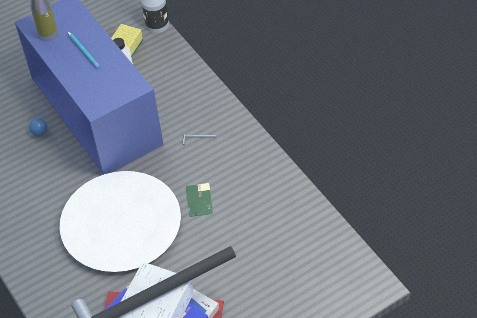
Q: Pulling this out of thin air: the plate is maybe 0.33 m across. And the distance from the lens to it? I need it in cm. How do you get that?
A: Real size ≈ 26.7 cm
Edge pixels: (60, 235), (179, 207)
Size in the image = √((179 - 60)² + (235 - 207)²) = 122 px
Focal length ≈ 1090 px
Distance = focal length × real size / size in the image = 1090 × 26.7 / 122 = 238.5 cm
